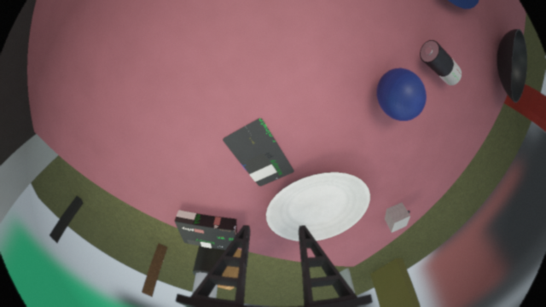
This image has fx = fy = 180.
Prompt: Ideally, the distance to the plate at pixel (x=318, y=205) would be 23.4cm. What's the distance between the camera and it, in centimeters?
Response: 26.7 cm

